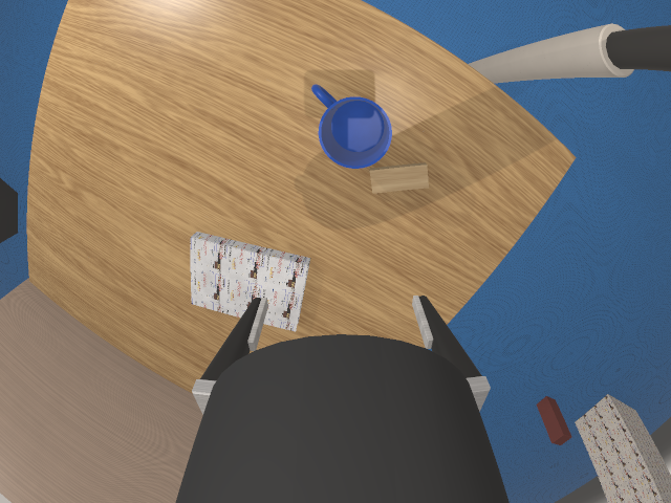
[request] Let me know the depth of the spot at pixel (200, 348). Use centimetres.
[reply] Somewhere near 66 centimeters.
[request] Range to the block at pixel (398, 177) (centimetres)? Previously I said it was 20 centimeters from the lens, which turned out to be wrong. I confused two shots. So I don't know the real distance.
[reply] It's roughly 45.3 centimeters from the lens.
